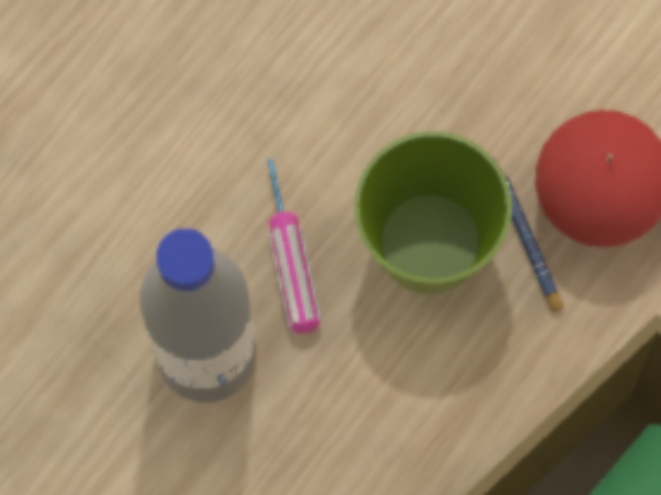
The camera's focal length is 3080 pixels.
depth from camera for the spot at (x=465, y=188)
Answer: Approx. 1.82 metres.
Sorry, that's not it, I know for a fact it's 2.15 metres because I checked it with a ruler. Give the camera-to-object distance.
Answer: 2.15 metres.
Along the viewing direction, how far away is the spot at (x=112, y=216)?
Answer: Approx. 2.18 metres.
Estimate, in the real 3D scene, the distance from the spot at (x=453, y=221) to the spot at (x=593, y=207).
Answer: Approx. 0.12 metres.
